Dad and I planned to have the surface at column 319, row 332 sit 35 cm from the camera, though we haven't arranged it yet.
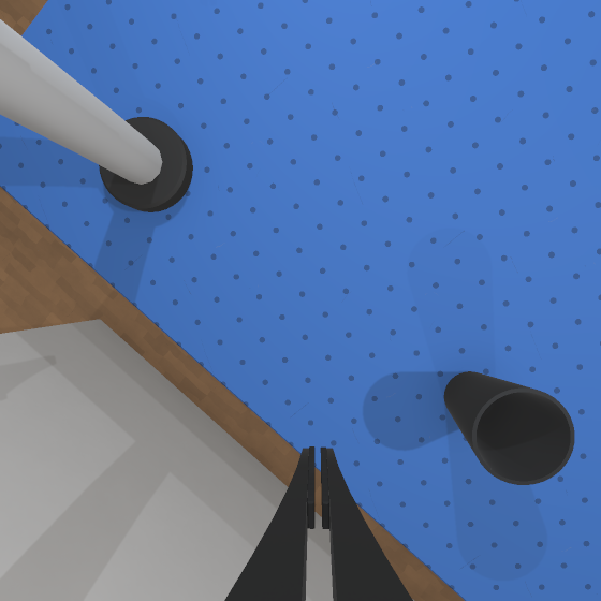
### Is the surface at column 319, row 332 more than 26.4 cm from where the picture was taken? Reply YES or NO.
YES

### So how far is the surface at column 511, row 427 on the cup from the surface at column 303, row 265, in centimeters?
~24.3 cm

